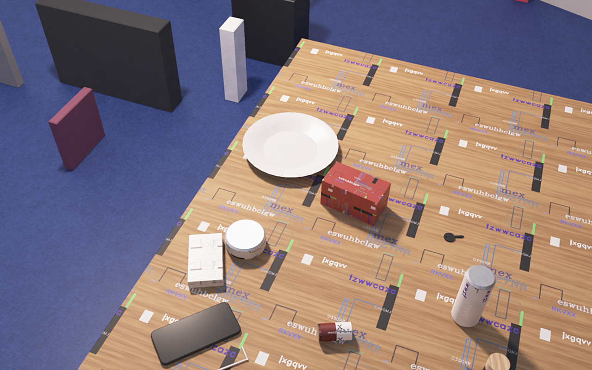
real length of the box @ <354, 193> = 15 cm
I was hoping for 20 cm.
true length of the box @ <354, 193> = 15 cm
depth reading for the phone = 112 cm
